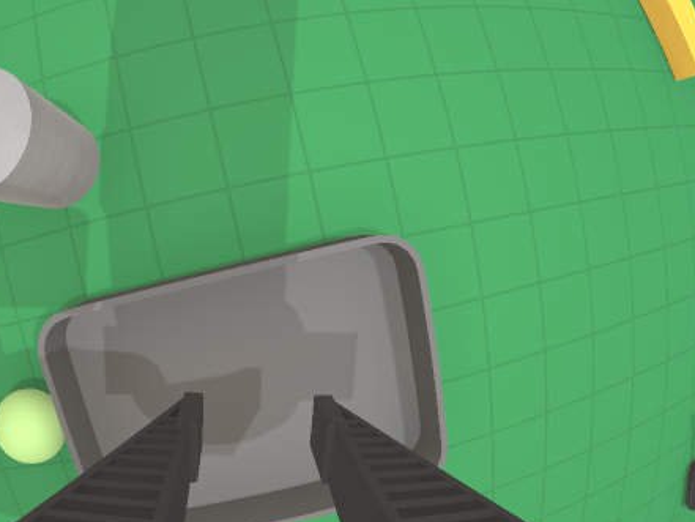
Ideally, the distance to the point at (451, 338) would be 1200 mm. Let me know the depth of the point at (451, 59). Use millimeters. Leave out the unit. 226
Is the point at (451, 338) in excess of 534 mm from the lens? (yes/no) No.
